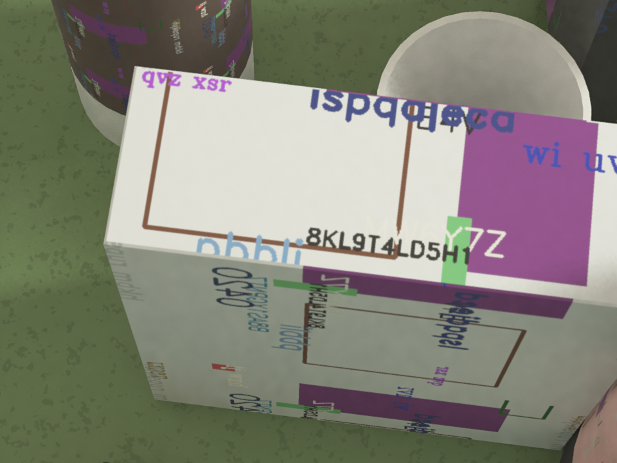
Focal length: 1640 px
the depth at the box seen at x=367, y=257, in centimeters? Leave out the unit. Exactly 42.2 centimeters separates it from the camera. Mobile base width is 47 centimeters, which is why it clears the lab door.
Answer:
42.2
